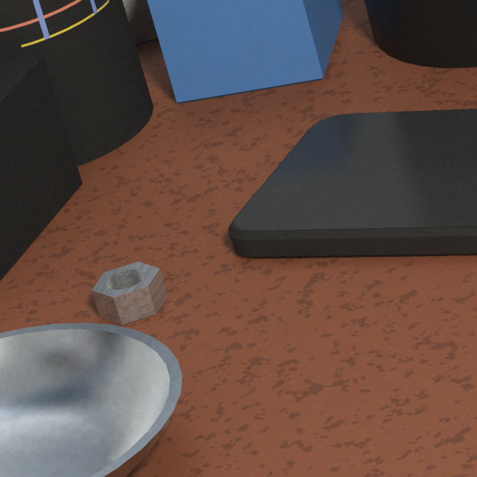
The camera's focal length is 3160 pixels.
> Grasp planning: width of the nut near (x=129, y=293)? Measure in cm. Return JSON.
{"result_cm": 1.8}
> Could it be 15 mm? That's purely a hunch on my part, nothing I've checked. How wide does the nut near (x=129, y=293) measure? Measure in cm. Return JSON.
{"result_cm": 1.8}
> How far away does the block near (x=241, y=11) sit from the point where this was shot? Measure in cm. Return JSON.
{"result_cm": 91.2}
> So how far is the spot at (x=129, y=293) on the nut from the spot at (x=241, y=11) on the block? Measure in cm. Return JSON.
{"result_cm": 13.4}
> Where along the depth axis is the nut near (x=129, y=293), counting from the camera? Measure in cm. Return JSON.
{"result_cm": 80.9}
